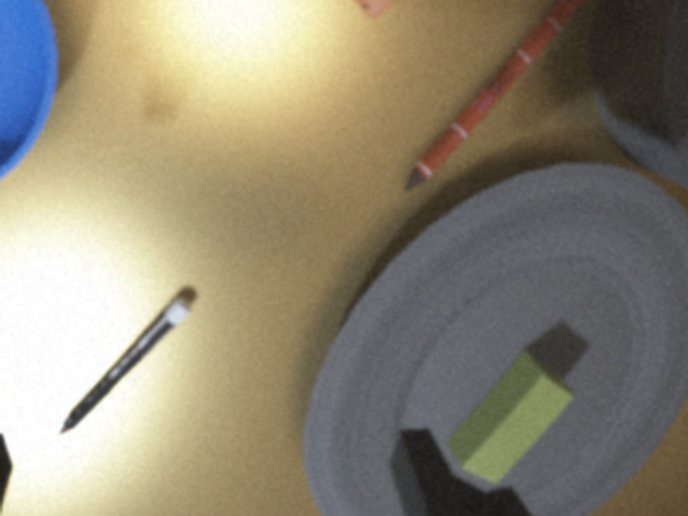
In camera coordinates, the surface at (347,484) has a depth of 273mm.
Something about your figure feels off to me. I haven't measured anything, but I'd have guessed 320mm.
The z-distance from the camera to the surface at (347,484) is 273mm.
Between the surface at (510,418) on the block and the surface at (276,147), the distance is 167mm.
